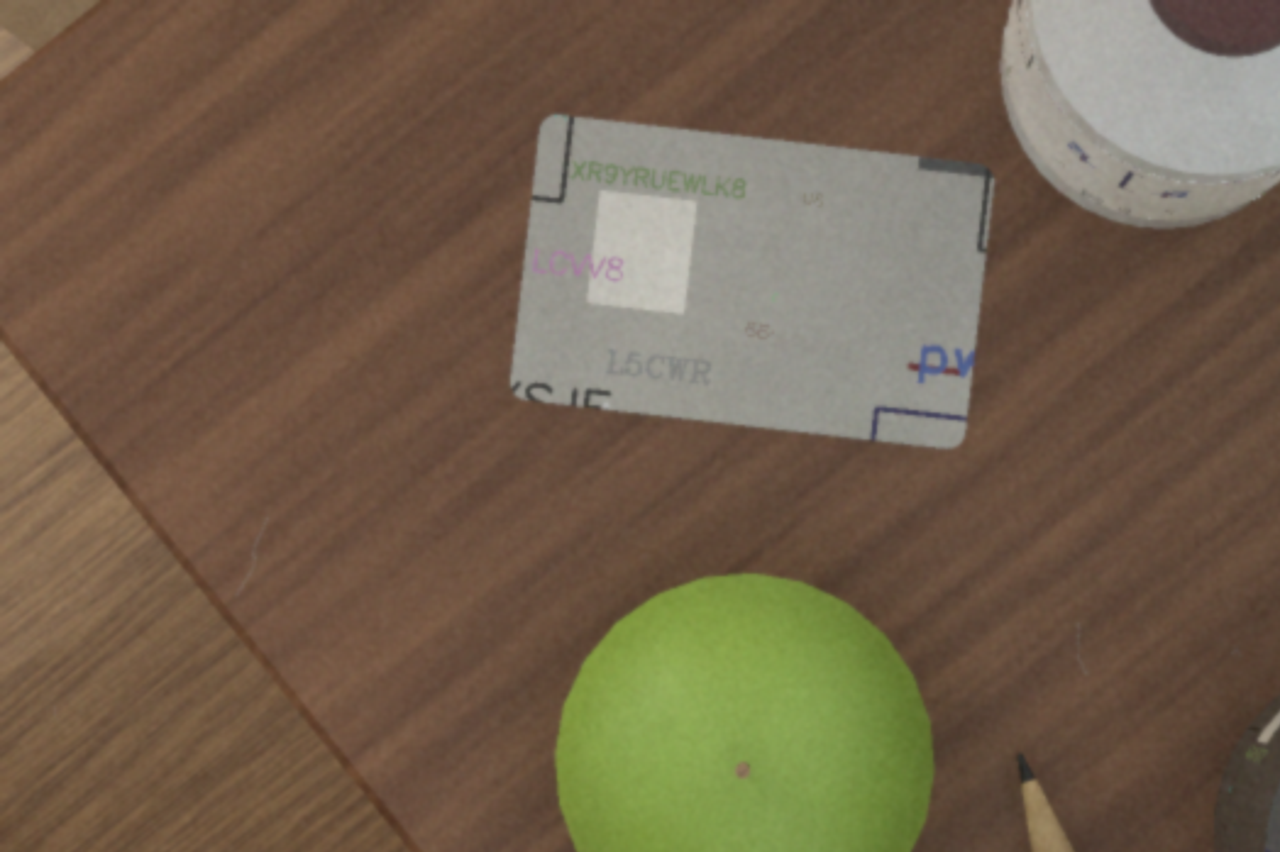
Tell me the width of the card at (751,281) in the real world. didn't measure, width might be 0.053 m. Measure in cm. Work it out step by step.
Depth ≈ 72.4 cm
Opposite edges: (735, 424), (768, 140)
Size in the image = √((768 − 735)² + (424 − 140)²) = 286 px
Focal length ≈ 3850 px
Actual size = depth × size in the image ÷ focal length = 72.4 × 286 ÷ 3850 = 5.4 cm
